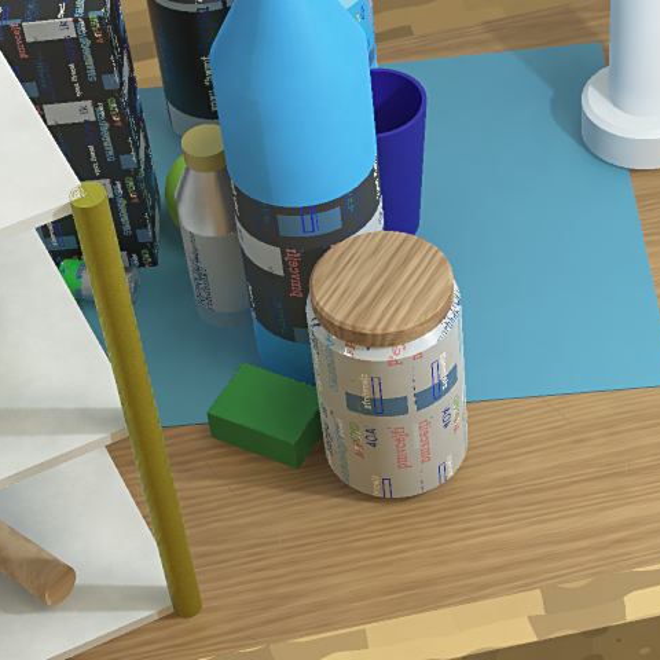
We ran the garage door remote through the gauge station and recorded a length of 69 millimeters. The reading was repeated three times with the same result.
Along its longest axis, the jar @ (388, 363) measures 160 millimeters.
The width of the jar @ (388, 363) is 83 millimeters.
